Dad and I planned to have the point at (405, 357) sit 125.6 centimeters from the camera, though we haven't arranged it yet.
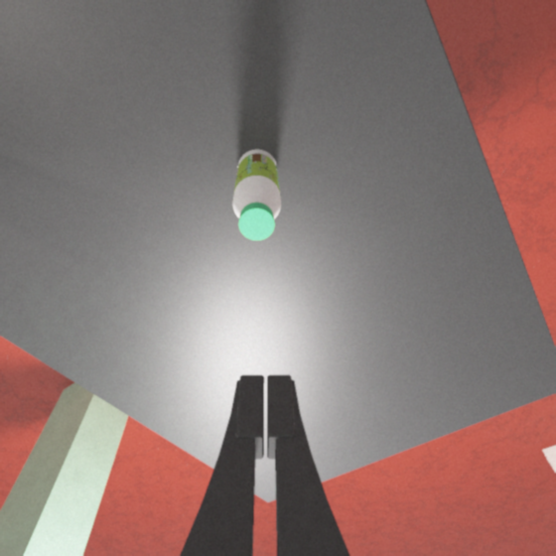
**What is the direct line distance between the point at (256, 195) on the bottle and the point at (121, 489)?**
~257.4 centimeters.

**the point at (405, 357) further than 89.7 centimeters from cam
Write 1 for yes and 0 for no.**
0

